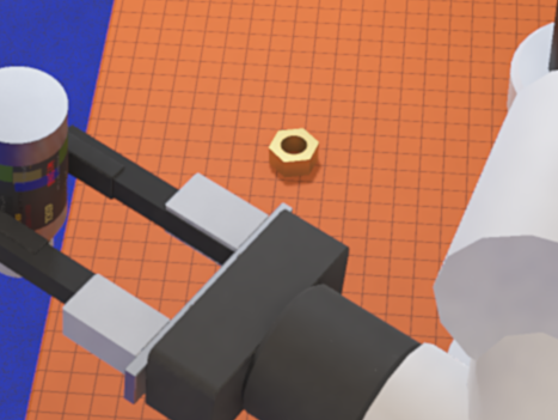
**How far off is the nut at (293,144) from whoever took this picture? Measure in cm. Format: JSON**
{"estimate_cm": 122}

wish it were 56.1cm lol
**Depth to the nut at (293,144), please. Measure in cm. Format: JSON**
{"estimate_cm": 122}

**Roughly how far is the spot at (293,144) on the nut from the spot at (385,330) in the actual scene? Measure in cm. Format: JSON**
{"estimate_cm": 39.8}

